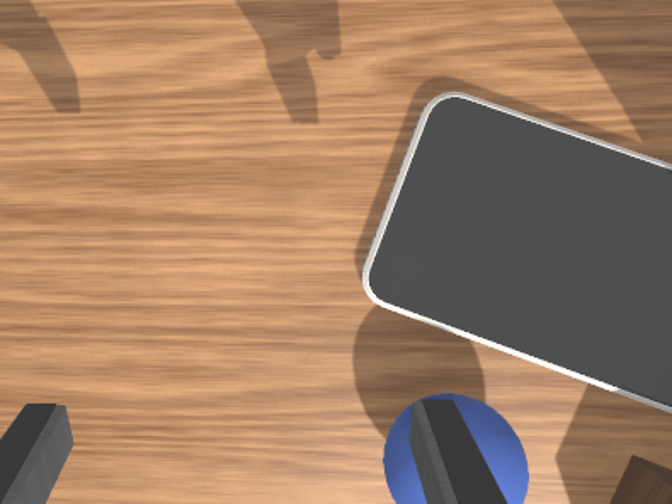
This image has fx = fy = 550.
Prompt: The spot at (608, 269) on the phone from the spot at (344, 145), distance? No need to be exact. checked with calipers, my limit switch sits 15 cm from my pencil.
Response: about 9 cm

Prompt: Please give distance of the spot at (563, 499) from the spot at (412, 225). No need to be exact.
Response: about 11 cm

